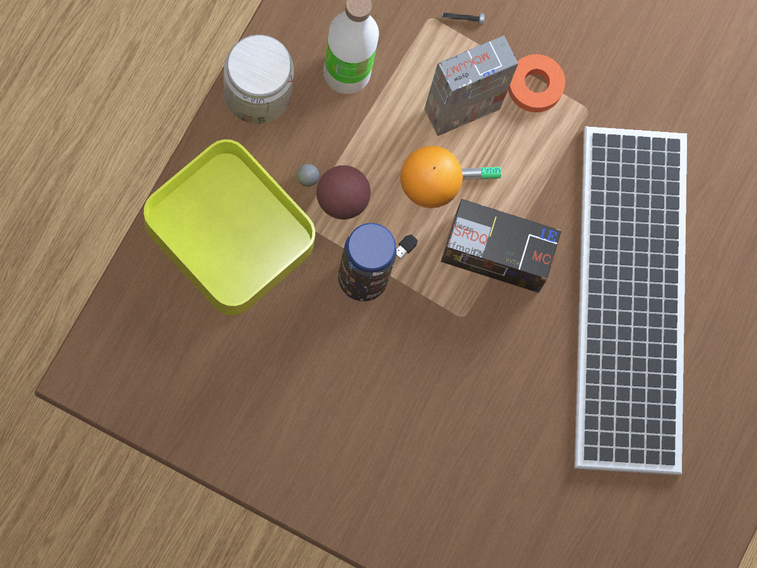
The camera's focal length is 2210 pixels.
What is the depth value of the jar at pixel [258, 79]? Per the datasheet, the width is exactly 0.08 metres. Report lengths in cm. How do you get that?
Actual size = 8.0 cm (given)
Edge pixels: (224, 78), (293, 80)
Size in the image = sqrt((293 - 224)^2 + (80 - 78)^2) = 69 px
Depth = focal length * actual size / size in the image = 2210 * 8.0 / 69 = 256.2 cm
